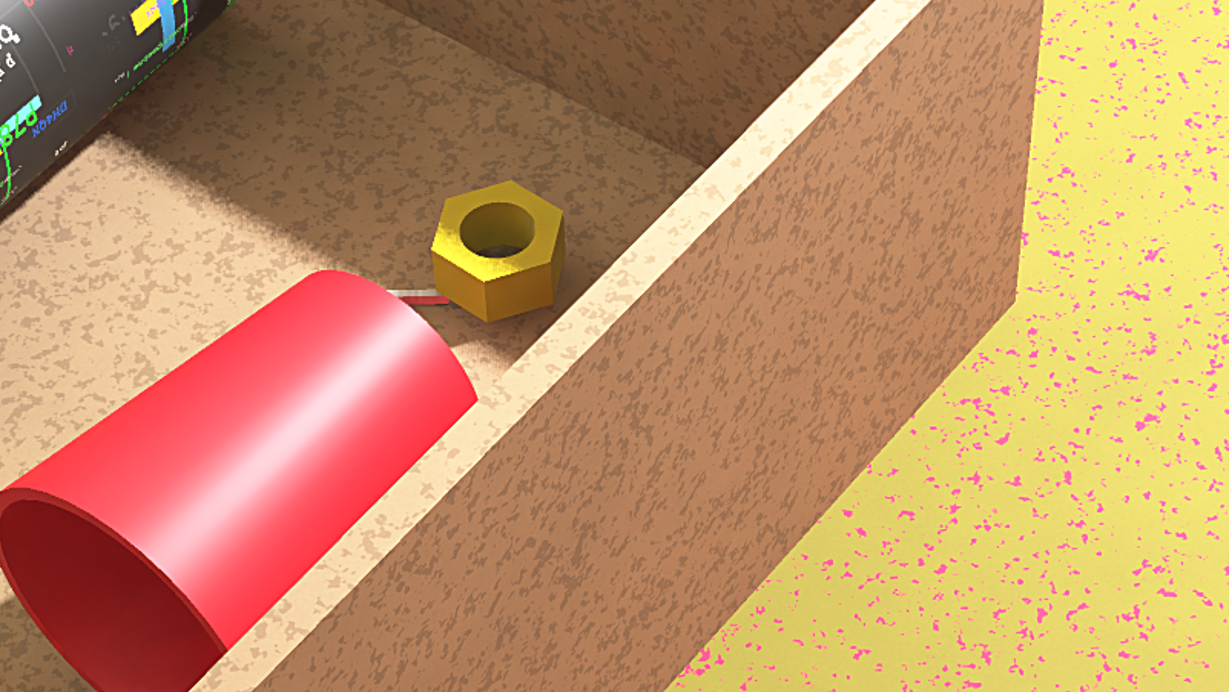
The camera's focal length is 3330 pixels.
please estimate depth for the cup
about 24.1 in
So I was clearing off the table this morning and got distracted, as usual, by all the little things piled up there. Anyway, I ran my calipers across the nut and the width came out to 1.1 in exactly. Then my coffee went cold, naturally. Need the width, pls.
1.1 in
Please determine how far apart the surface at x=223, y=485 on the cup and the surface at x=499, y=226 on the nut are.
about 5.4 in
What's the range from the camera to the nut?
about 28.7 in
